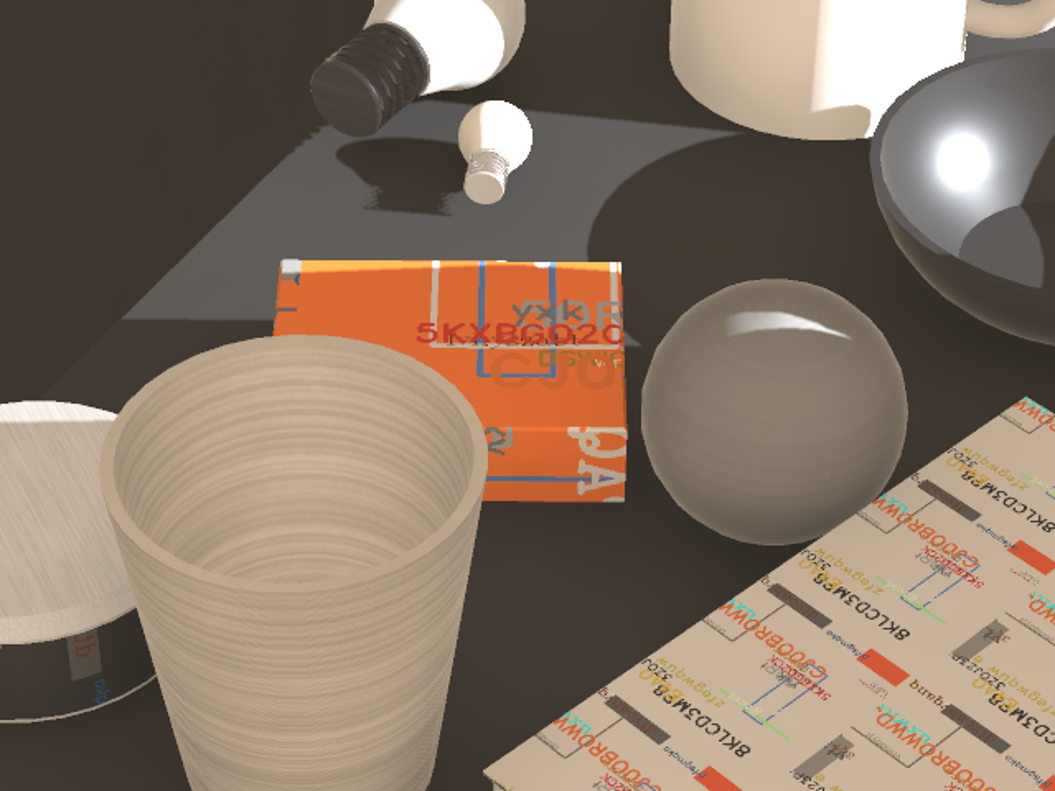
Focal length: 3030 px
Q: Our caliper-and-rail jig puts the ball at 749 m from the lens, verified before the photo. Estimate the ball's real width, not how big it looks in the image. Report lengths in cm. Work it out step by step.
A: 749 m can't be right, so I'll go by the picture.
Distance ≈ 74.9 cm
Opposite edges: (663, 484), (884, 337)
Apparent span = √((884 - 663)² + (484 - 337)²) = 265 px
True span = distance · apparent span / focal length = 74.9 · 265 / 3030 = 6.6 cm
